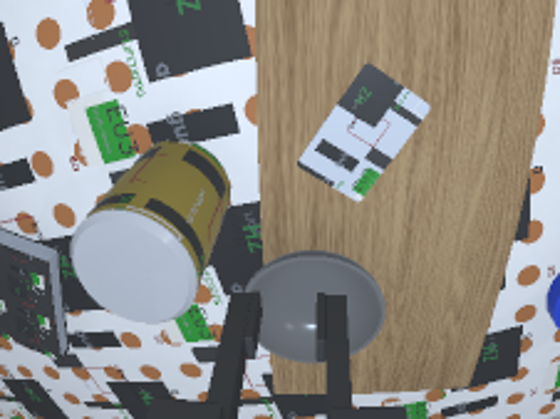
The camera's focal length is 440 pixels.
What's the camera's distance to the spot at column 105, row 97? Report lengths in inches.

Around 11.5 in.

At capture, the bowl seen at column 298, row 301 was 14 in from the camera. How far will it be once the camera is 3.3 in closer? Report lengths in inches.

Going by the figure you gave, it's 10.7 in.

